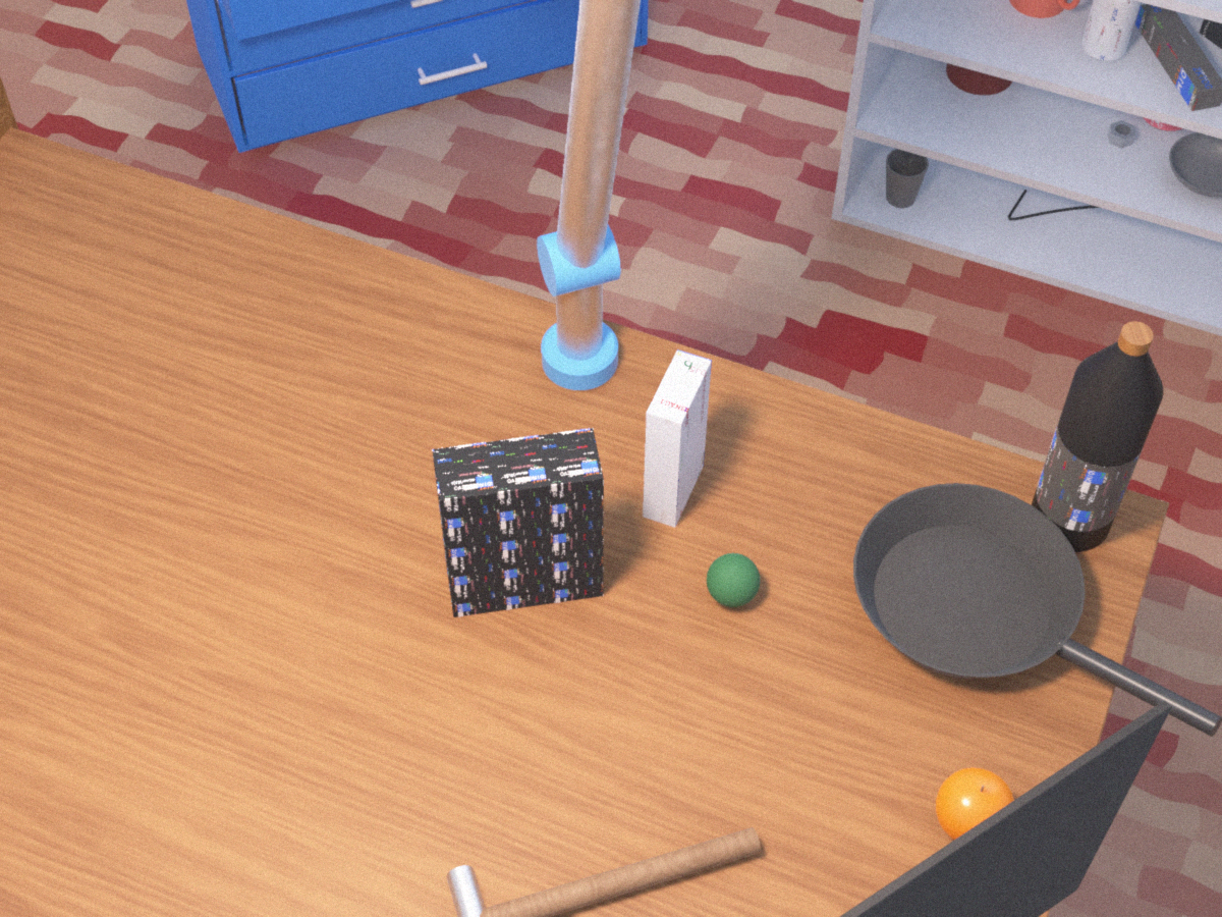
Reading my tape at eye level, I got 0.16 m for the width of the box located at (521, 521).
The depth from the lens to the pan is 1.93 m.
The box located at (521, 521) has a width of 0.16 m.
